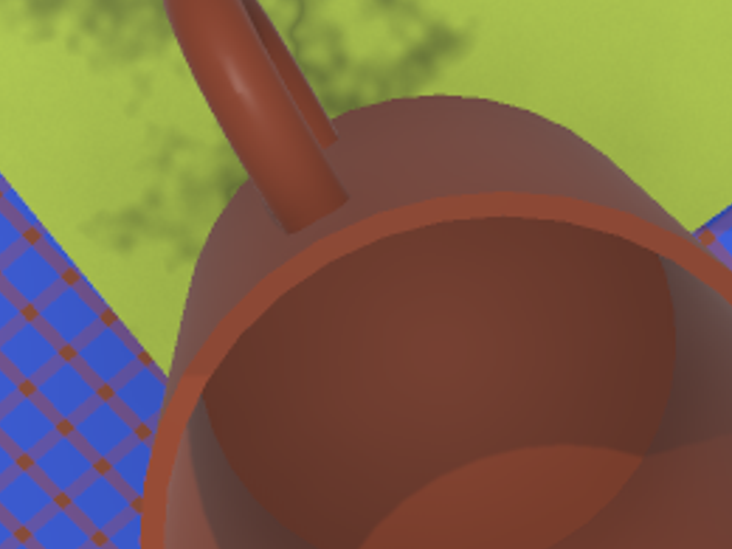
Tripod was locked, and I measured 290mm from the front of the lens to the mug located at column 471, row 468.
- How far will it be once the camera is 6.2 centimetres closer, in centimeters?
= 22.8
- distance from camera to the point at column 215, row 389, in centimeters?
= 28.4
